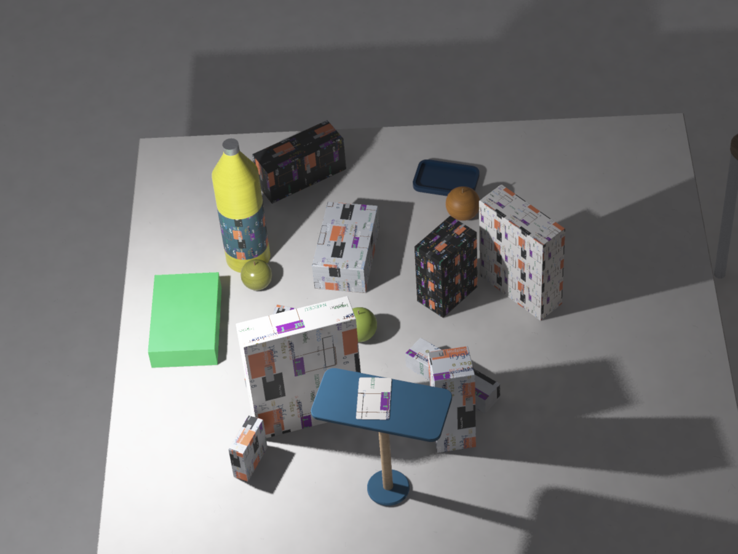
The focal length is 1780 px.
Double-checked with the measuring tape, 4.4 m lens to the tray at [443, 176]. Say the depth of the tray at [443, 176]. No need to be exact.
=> 4.4 m
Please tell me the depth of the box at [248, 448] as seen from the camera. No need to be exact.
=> 3.8 m
